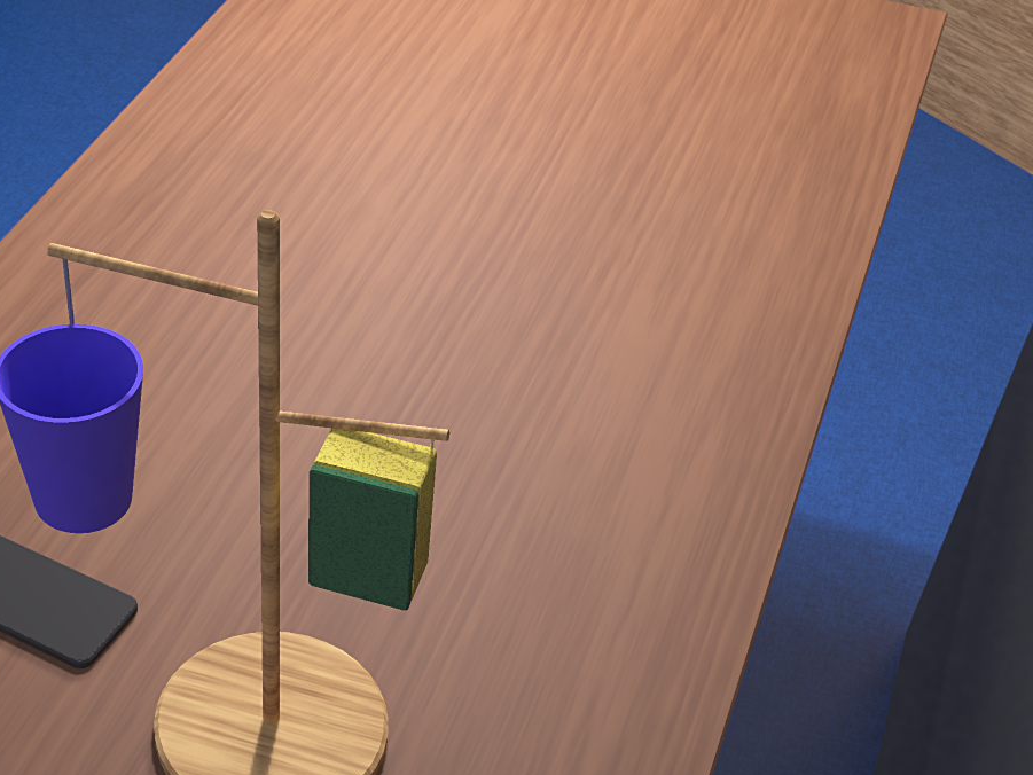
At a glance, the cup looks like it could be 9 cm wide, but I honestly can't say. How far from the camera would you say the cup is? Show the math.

True span: about 6.7 cm
Edges: (8, 428), (138, 428)
Apparent span = 138 - 8 = 130 px
Focal length: about 1660 px
Distance from the camera = focal length * true span / apparent span = 1660 * 6.7 / 130 = 85.6 cm
